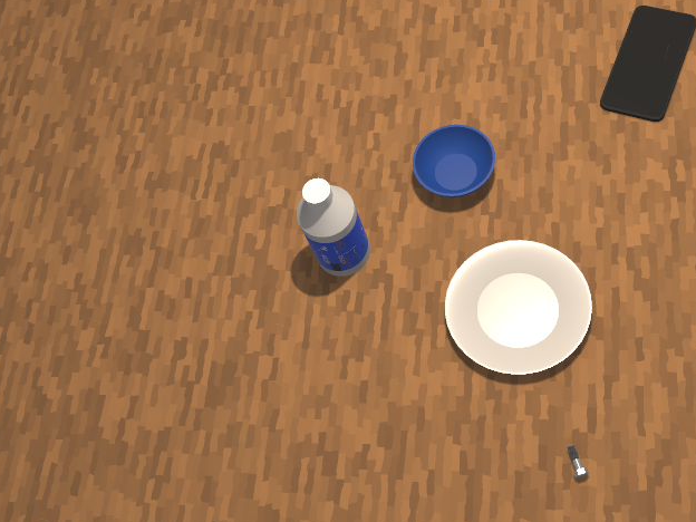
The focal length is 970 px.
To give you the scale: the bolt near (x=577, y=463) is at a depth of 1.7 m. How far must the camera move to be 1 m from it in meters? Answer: 0.7 m.
